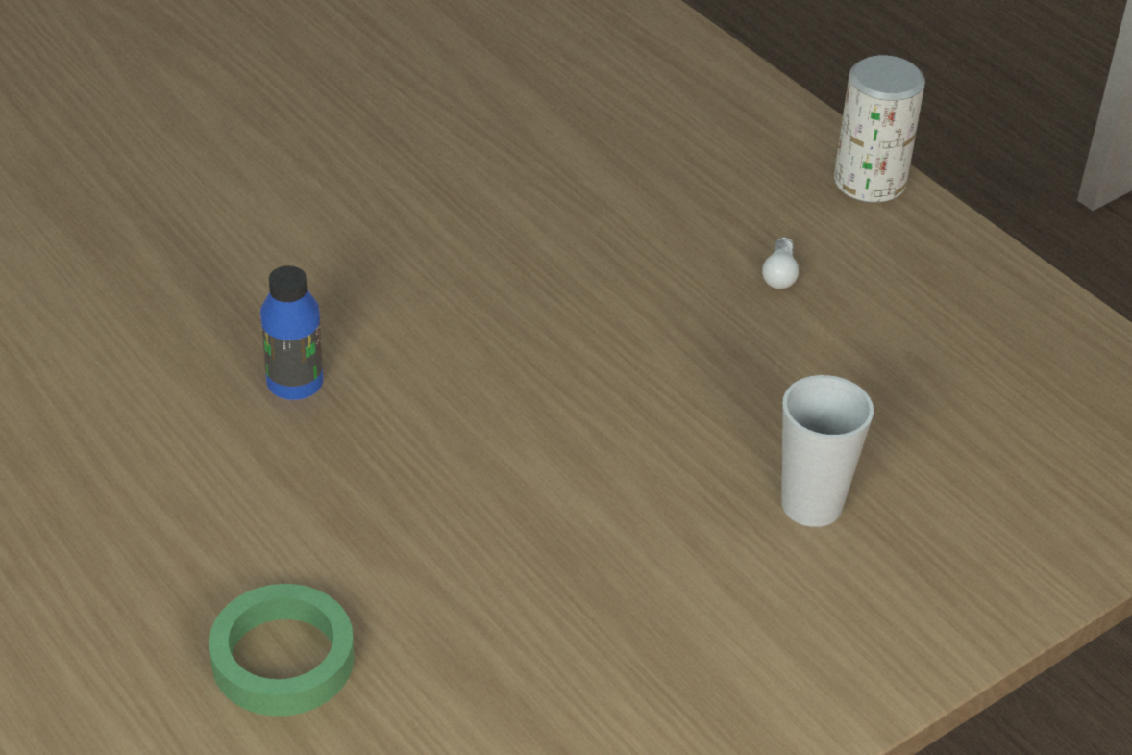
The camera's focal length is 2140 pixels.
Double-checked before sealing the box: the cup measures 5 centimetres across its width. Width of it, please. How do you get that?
Actual size ≈ 5.0 cm (your figure)
There's nothing to calculate: the width is 5.0 cm.
